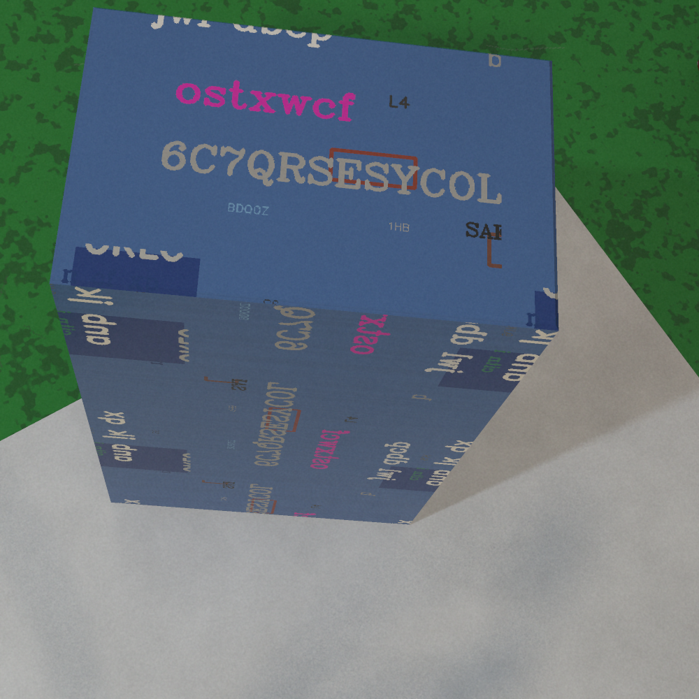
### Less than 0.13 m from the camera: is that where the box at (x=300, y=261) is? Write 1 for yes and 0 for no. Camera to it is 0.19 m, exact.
0

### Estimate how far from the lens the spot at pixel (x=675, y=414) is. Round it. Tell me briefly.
The depth is 0.35 m.

